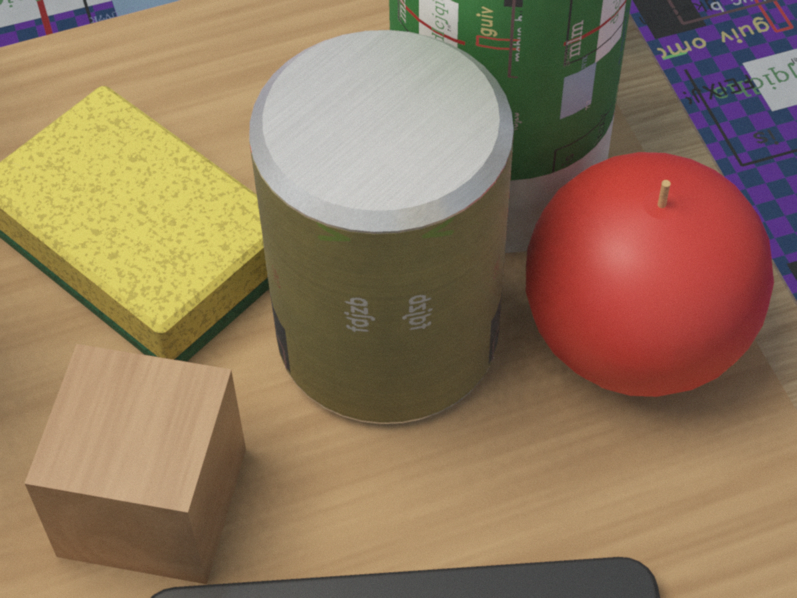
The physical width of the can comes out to 0.071 m.
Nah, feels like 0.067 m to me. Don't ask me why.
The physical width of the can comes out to 0.071 m.
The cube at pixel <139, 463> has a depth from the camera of 0.453 m.
